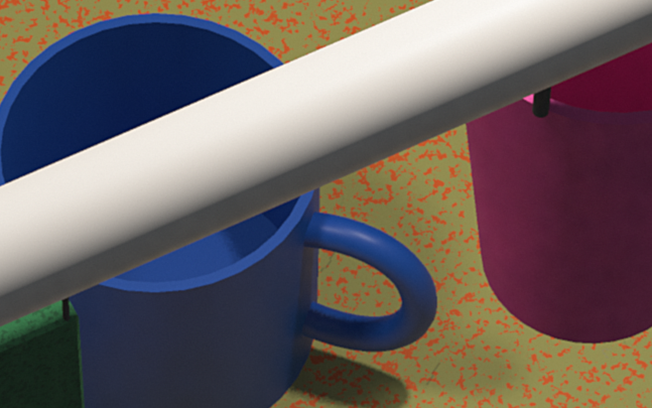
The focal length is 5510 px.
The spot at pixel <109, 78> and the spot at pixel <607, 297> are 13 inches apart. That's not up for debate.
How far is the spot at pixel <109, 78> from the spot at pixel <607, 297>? 13 inches
